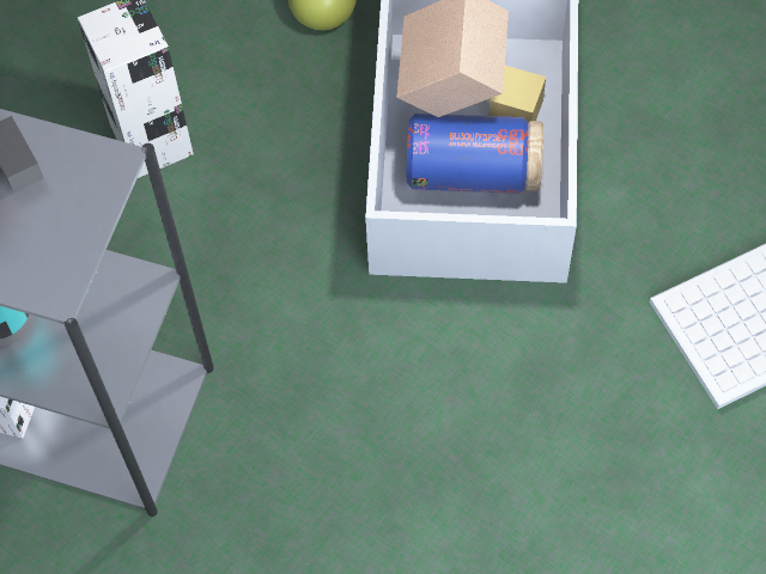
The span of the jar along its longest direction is 0.13 meters.
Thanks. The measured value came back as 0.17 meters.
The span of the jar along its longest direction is 0.17 meters.
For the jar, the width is 0.09 meters.
